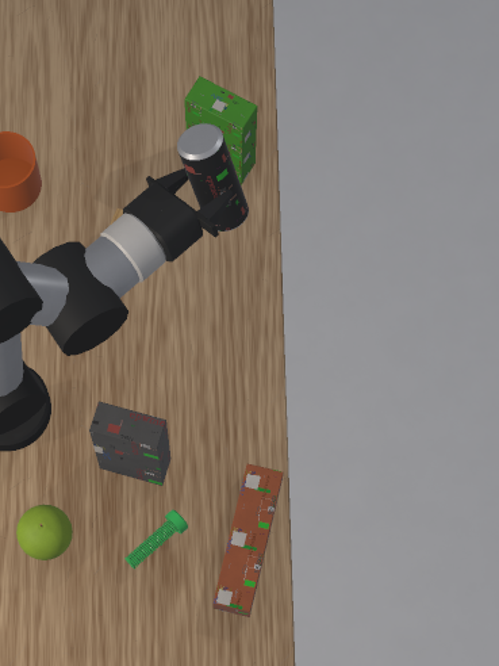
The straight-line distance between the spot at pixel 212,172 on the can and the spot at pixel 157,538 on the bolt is 1.6 feet.
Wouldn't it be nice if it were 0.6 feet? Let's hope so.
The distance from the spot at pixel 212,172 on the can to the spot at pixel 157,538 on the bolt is 1.6 feet.
